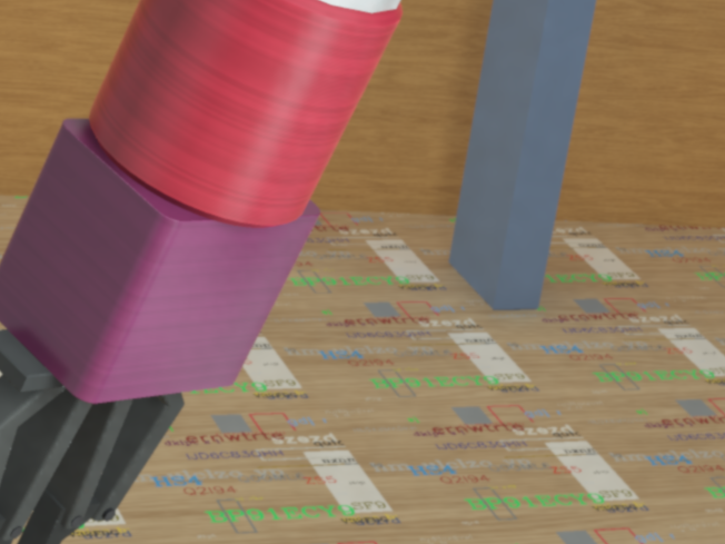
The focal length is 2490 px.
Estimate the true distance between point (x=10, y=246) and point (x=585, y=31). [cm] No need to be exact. Point (x=10, y=246) and point (x=585, y=31) are 305 centimeters apart.
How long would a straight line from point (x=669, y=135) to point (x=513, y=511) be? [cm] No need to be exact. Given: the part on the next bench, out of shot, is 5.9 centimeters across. Point (x=669, y=135) and point (x=513, y=511) are 120 centimeters apart.
